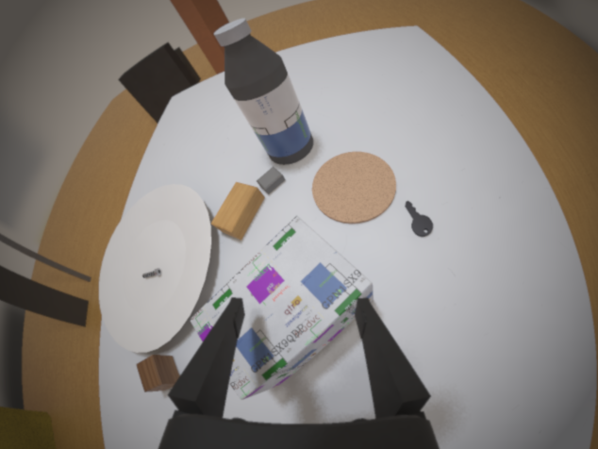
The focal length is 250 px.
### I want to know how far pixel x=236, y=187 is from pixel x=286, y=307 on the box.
16.2 centimetres

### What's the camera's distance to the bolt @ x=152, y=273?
26.5 centimetres

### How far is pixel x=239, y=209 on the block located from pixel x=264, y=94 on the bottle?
11.7 centimetres

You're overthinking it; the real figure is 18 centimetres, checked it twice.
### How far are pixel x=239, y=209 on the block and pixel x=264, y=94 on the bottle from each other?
18 centimetres

